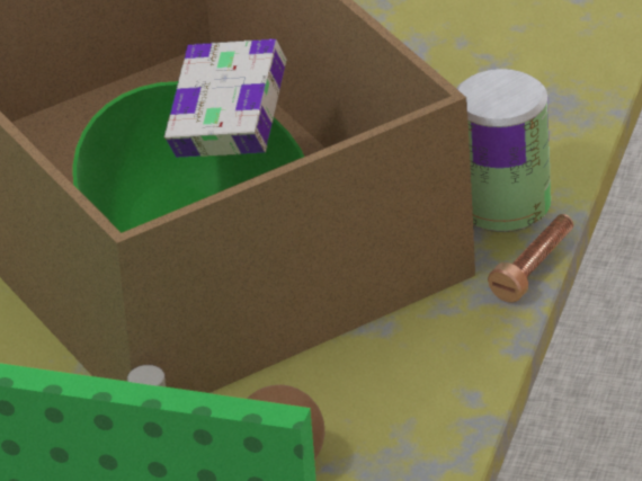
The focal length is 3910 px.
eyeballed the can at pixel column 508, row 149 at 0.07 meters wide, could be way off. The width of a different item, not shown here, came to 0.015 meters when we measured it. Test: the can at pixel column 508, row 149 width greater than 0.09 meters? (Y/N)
N

